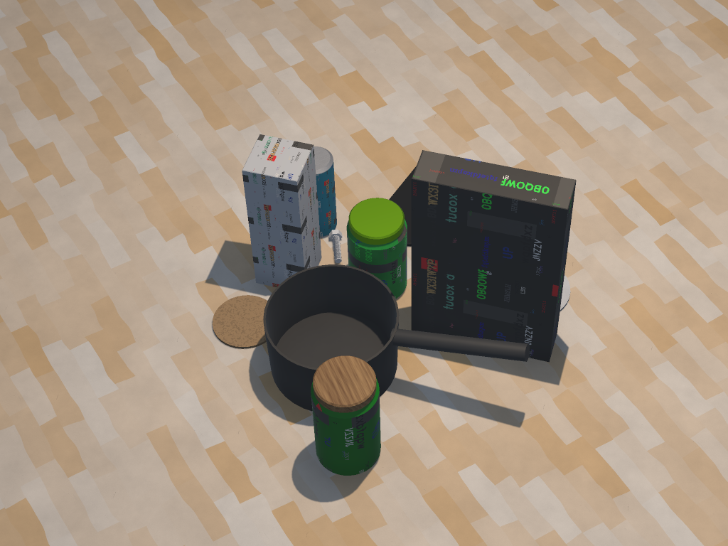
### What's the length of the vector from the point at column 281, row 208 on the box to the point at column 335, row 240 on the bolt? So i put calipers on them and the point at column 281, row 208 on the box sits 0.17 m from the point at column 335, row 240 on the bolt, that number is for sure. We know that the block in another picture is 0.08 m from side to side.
0.17 m

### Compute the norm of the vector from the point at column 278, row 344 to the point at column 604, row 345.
0.4 m

